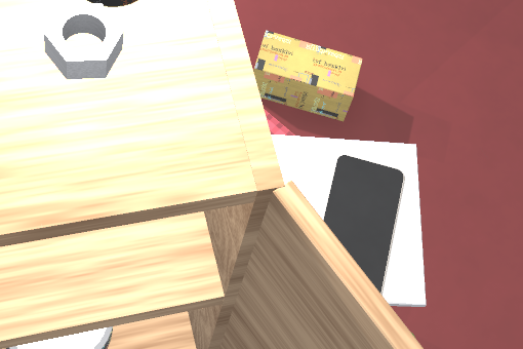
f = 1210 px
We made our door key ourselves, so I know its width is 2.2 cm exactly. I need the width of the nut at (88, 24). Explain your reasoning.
Depth ≈ 69.1 cm
Edge pixels: (44, 41), (122, 41)
Span in the image = 122 - 44 = 78 px
Real span = depth * span in the image / focal length = 69.1 * 78 / 1210 = 4.5 cm
